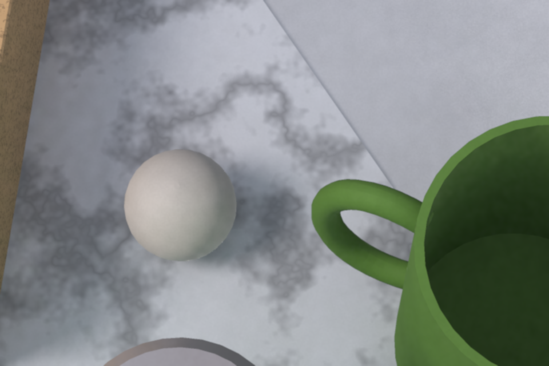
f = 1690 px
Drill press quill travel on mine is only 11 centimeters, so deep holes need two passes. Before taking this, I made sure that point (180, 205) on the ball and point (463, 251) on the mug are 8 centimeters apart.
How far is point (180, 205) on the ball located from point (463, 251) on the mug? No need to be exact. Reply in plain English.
You said it's 8 centimeters.
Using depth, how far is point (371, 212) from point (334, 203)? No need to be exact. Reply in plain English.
Straight line: 1 centimeter.
